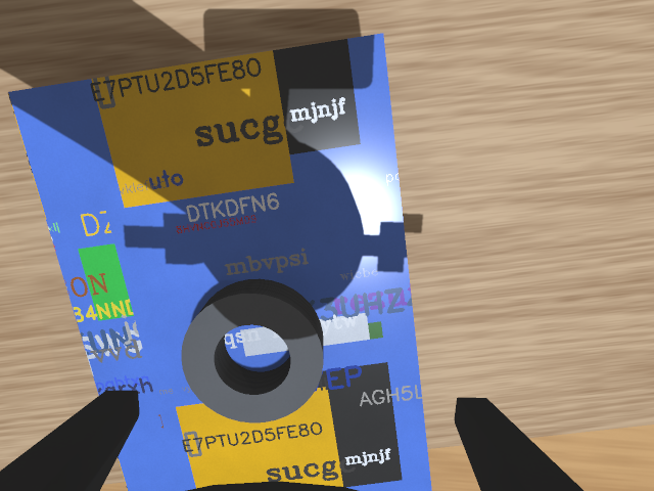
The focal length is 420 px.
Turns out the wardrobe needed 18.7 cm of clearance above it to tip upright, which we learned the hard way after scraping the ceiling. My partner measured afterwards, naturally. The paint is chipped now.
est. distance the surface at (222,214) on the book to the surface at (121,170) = 4.5 cm
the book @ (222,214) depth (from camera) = 18.1 cm
